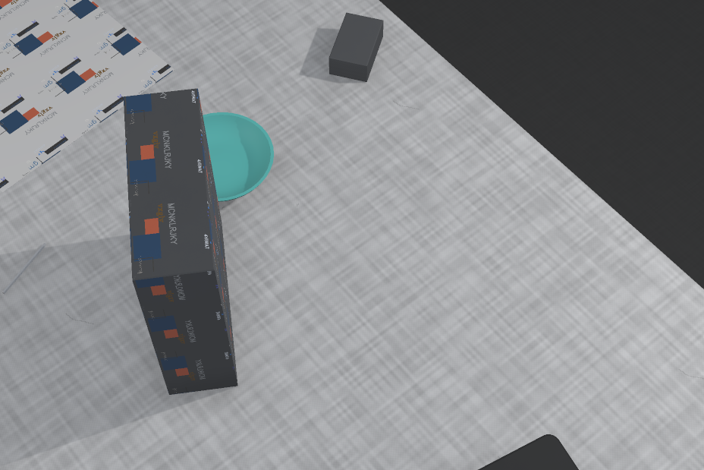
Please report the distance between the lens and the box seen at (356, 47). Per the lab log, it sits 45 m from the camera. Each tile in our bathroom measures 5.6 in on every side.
Roughly 44.9 in. The 45 m figure must have the wrong number or unit.

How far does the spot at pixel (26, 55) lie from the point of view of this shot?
46.1 in.

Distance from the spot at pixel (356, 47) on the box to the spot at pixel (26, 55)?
13.2 in.

